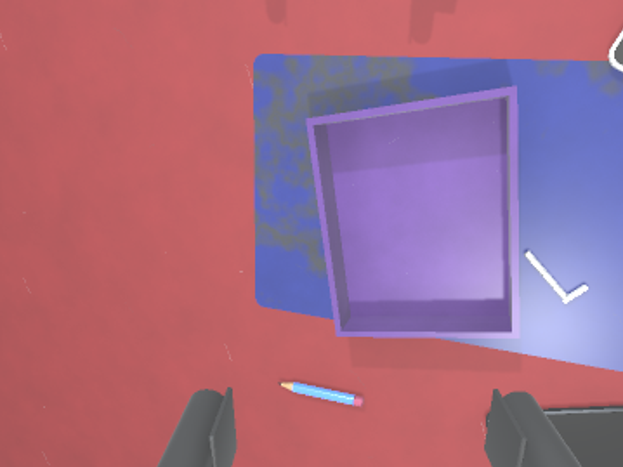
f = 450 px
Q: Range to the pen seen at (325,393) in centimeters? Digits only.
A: 47.3
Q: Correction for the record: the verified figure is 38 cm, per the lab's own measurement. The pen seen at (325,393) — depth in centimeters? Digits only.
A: 38
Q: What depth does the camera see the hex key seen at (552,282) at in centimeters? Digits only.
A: 30.2
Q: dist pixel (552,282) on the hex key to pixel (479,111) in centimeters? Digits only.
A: 12.4
